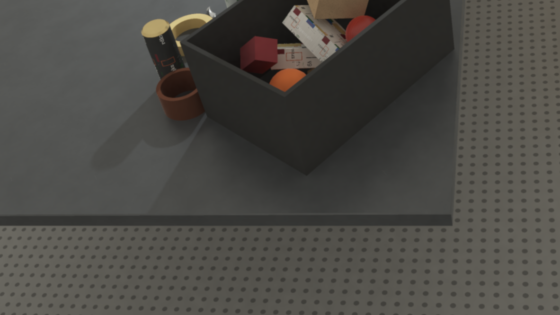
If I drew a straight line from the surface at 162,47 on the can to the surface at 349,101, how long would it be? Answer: 1.2 ft
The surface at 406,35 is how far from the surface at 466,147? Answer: 3.1 ft
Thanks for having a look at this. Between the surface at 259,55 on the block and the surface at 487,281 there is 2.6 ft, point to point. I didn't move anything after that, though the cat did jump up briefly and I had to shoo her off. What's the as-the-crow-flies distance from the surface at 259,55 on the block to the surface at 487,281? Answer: 2.6 ft
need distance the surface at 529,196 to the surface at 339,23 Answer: 2.3 ft
